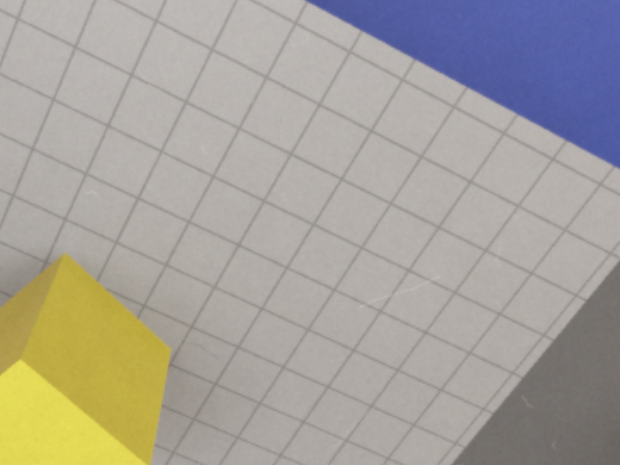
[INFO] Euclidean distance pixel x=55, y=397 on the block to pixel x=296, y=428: 12.9 cm
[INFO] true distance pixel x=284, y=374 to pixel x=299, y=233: 6.5 cm
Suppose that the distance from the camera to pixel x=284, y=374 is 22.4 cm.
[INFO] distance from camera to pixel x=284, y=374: 22.4 cm
